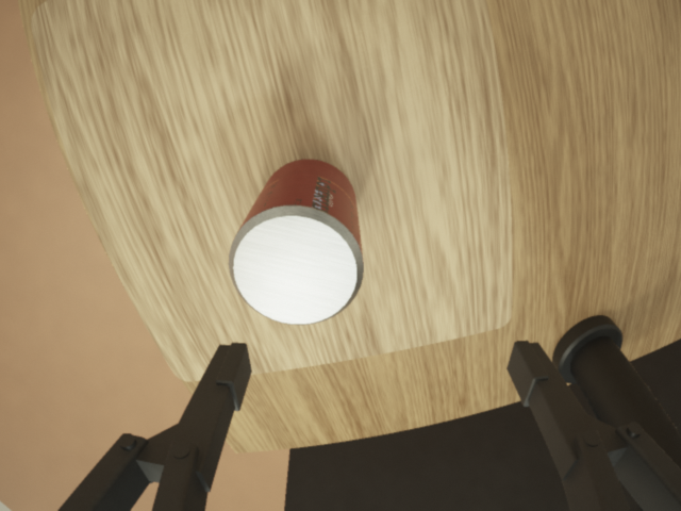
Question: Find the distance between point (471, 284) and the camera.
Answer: 0.336 m

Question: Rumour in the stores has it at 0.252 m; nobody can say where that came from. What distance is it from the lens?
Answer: 0.336 m

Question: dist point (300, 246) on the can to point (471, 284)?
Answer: 0.201 m

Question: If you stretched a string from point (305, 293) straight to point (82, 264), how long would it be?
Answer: 1.164 m

